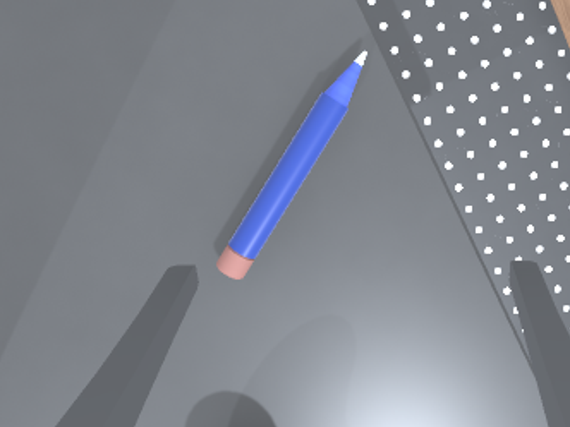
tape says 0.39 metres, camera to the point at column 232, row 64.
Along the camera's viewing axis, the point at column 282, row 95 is 0.393 metres out.
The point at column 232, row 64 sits 0.39 metres from the camera.
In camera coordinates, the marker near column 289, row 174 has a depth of 0.383 metres.
